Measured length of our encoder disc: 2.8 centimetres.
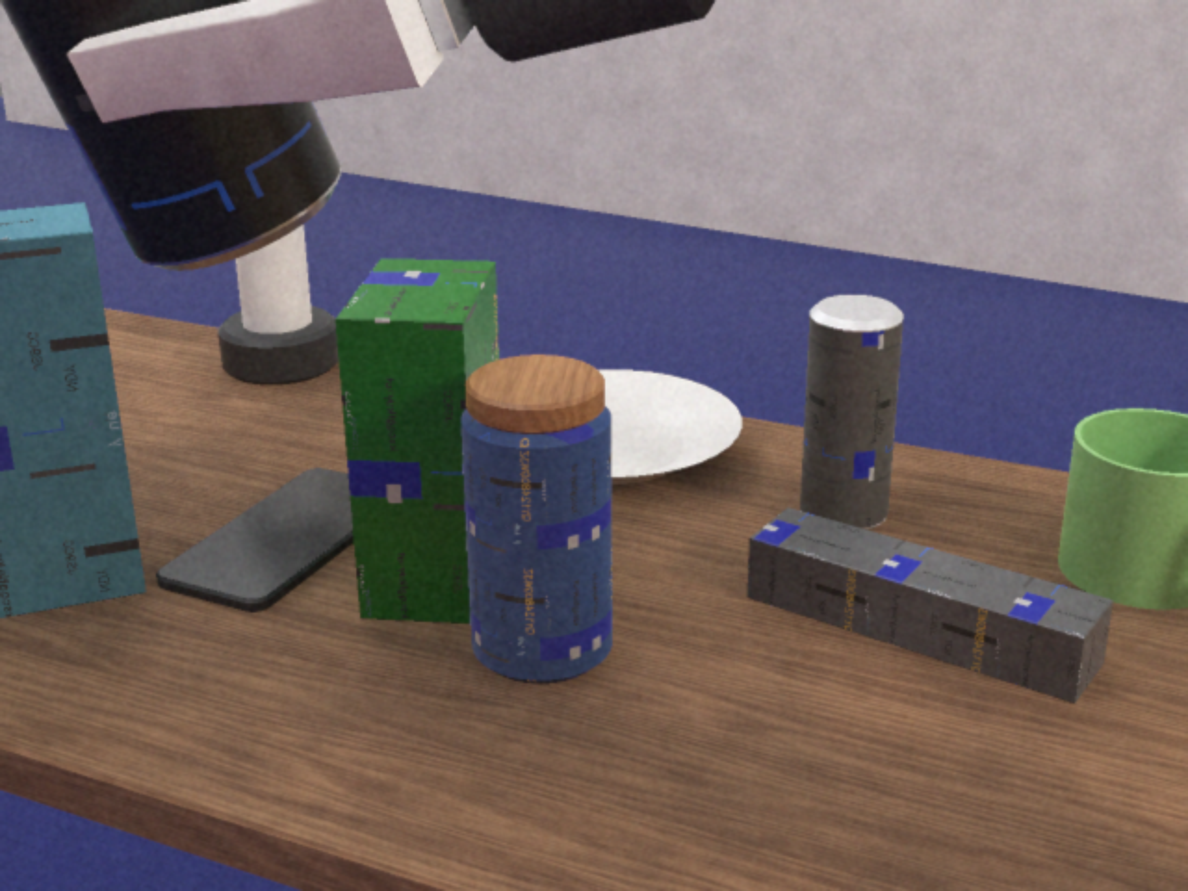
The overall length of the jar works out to 16.2 centimetres.
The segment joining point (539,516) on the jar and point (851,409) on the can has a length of 23.6 centimetres.
